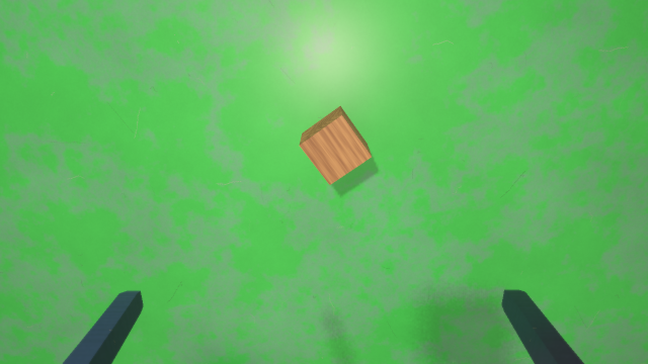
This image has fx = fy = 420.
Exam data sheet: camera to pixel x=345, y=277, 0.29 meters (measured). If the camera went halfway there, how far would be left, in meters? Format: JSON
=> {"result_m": 0.145}
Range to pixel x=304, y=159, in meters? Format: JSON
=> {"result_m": 0.261}
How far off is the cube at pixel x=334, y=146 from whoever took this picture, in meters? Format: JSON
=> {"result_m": 0.229}
